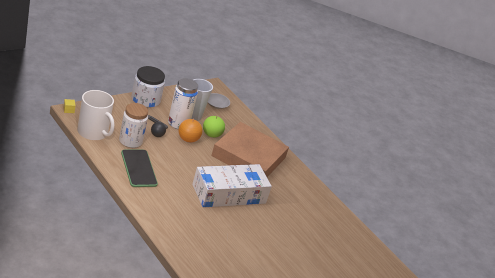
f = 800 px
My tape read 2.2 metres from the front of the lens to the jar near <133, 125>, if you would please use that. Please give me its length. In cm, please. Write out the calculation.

Distance from the camera = 220.0 cm (given)
Edge pixels: (129, 147), (138, 103)
Span in pixels = sqrt((138 - 129)^2 + (147 - 103)^2) = 45 px
Actual span = distance from the camera * span in pixels / focal length = 220.0 * 45 / 800 = 12.4 cm
